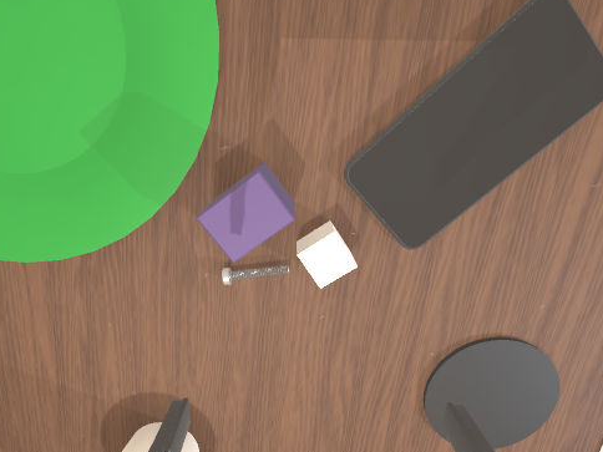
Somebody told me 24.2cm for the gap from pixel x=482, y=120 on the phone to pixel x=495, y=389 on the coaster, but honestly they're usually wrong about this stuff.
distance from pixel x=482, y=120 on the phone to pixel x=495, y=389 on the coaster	19.6cm.
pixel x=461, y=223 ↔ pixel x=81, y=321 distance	27.5cm.
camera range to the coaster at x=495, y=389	28.3cm.
